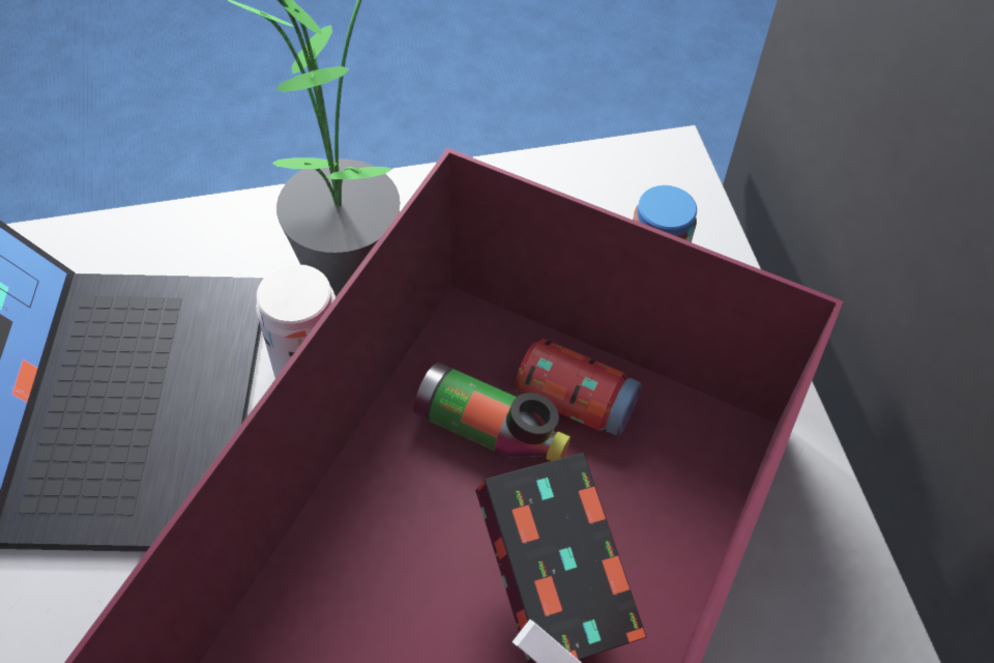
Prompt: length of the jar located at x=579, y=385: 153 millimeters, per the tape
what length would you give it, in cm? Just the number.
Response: 15.3

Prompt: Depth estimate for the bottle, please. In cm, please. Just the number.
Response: 133.1

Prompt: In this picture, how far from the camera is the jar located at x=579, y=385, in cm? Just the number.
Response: 135

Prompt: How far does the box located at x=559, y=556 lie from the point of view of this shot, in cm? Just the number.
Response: 114.7

